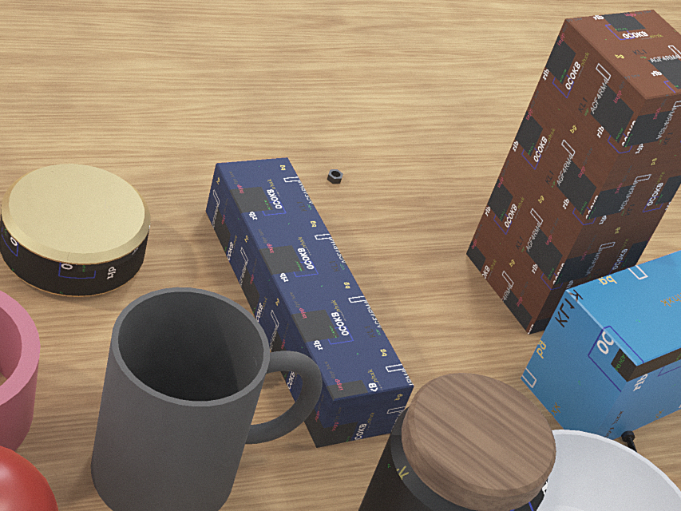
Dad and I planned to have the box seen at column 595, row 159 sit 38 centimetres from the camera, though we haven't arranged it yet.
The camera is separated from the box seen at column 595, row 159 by 68.4 centimetres.
